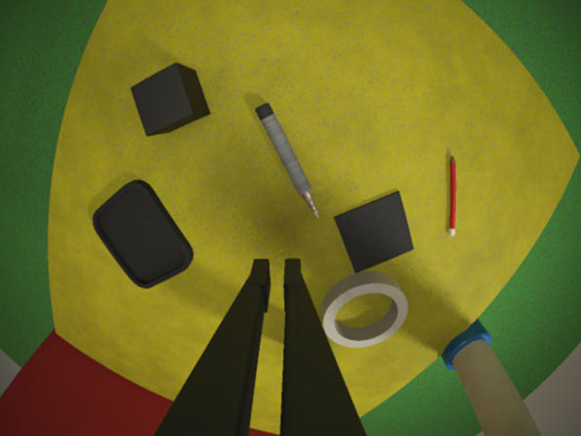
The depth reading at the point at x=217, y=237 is 11 in.
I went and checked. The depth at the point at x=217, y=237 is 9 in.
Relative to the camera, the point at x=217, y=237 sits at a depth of 9 in.
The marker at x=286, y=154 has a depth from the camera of 8 in.
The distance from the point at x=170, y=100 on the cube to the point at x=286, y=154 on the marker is 4 in.
